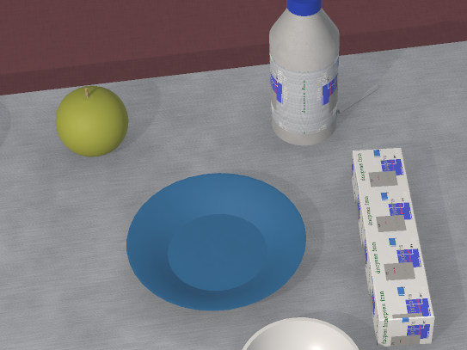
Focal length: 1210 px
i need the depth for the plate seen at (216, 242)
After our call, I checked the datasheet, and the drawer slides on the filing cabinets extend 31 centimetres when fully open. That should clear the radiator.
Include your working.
Actual size ≈ 14.8 cm
Endpoints: (126, 242), (305, 242)
Size in pixels = 305 - 126 = 179 px
Depth = focal length * actual size / size in pixels = 1210 * 14.8 / 179 = 100.0 cm
